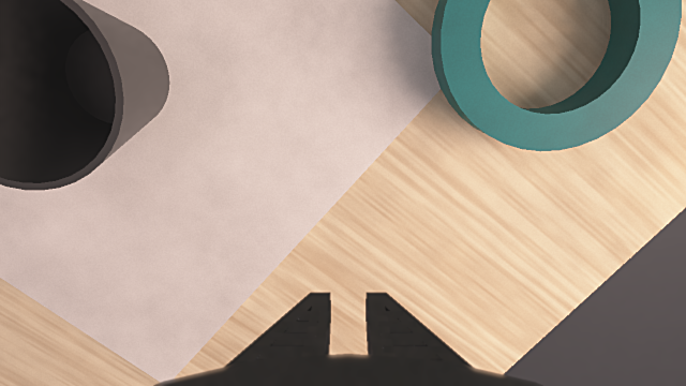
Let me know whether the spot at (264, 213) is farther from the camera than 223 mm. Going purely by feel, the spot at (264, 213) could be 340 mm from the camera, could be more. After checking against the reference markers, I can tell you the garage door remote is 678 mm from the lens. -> Yes
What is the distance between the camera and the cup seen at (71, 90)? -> 238 mm
